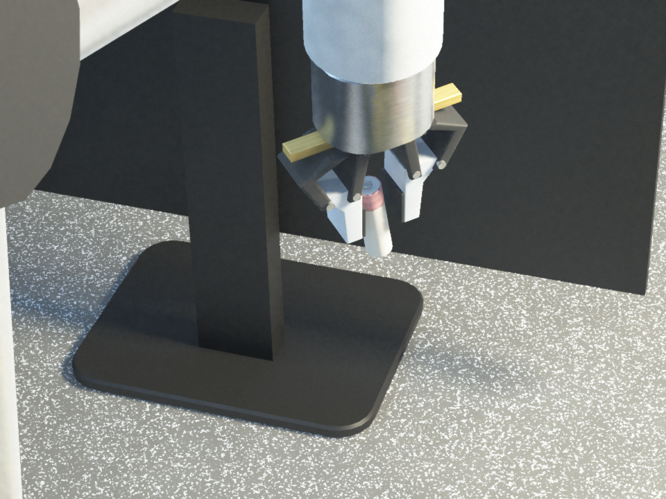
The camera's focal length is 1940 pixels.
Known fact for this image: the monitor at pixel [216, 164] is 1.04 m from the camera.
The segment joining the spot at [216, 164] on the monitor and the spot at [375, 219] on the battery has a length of 0.22 m.
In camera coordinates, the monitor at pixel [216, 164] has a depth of 1.04 m.
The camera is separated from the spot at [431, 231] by 1.05 m.
